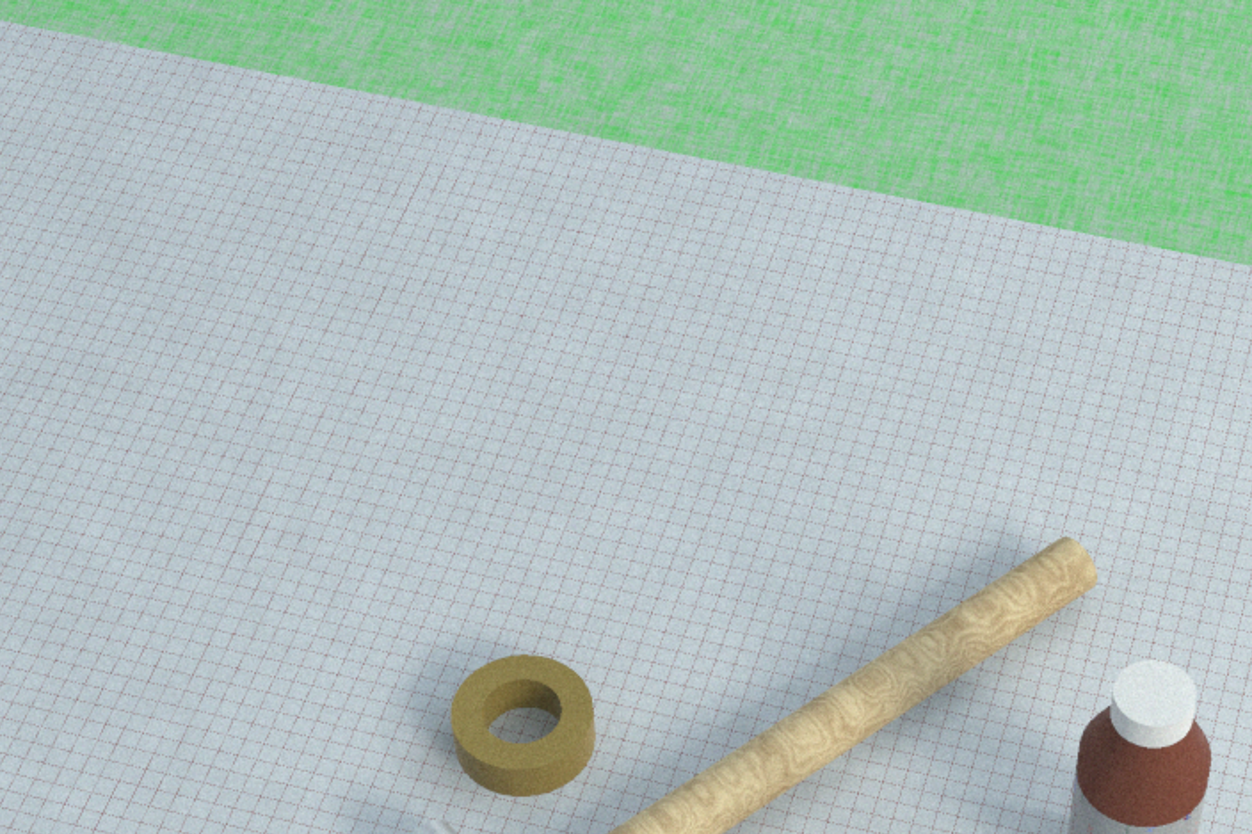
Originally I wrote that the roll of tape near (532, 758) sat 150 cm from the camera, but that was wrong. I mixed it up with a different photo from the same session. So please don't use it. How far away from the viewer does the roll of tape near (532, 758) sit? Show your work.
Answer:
Actual size: about 5.5 cm
Edge pixels: (454, 734), (592, 717)
Apparent size = sqrt((592 - 454)^2 + (734 - 717)^2) = 139 px
Focal length: about 3080 px
Distance from the camera = focal length * actual size / apparent size = 3080 * 5.5 / 139 = 121.9 cm
